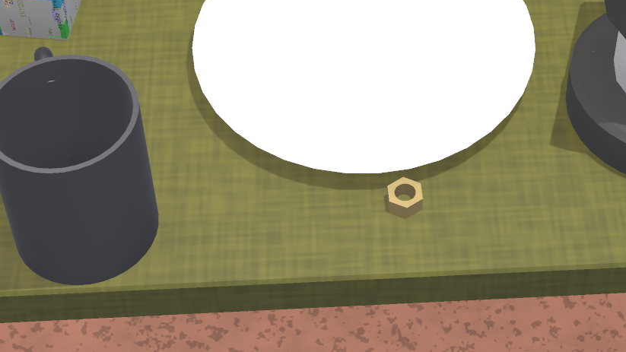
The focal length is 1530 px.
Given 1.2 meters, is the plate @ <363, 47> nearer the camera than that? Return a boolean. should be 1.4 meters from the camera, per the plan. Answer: True
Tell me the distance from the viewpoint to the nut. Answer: 0.88 meters.
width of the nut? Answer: 0.02 meters.
